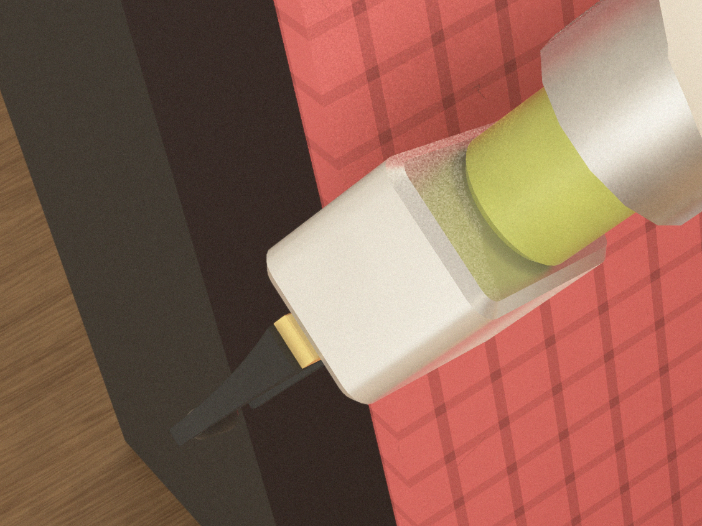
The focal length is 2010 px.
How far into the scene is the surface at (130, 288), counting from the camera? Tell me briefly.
About 74.8 in from the camera.
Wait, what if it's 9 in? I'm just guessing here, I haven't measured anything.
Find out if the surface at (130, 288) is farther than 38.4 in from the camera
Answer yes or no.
yes
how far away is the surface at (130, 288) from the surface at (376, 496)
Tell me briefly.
Around 12.3 in, point to point.
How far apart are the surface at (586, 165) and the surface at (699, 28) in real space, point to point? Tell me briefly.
Estimated: 2.7 in.
